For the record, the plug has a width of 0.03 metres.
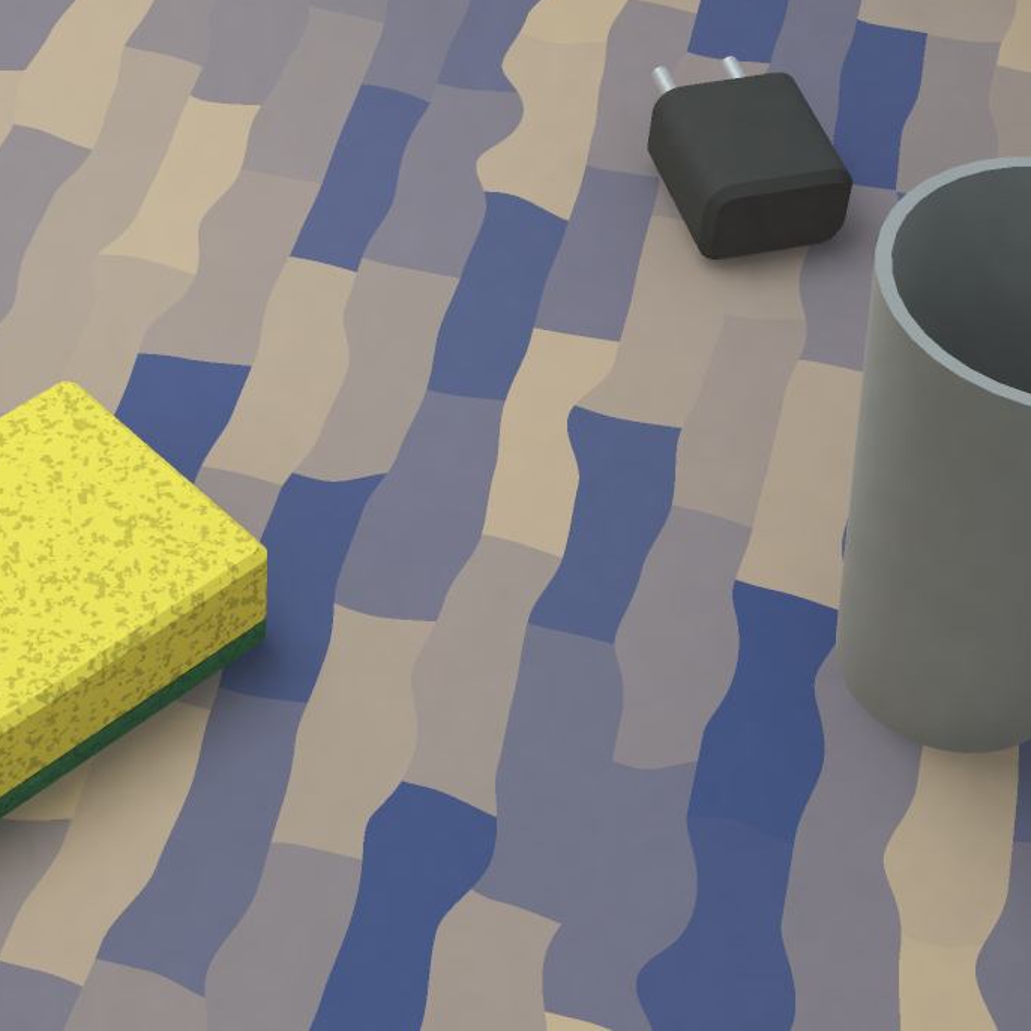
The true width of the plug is 0.03 metres.
